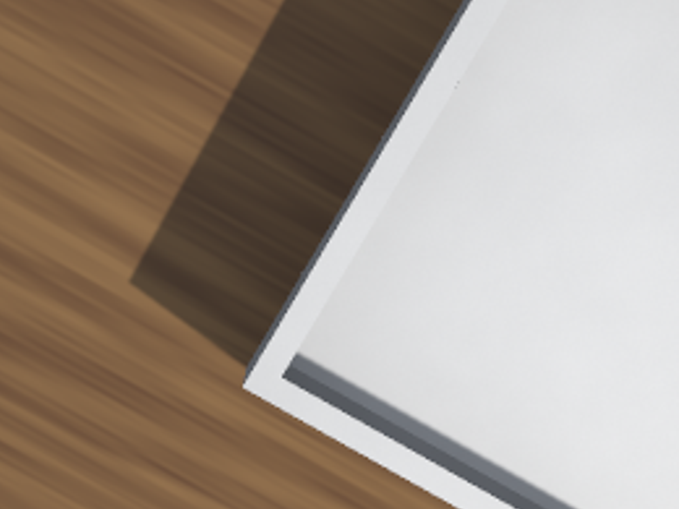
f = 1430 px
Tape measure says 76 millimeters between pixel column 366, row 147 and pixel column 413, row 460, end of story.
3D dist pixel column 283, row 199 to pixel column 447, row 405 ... 65 millimeters
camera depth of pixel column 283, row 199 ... 354 millimeters
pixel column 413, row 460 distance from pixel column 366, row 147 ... 76 millimeters
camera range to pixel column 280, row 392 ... 342 millimeters
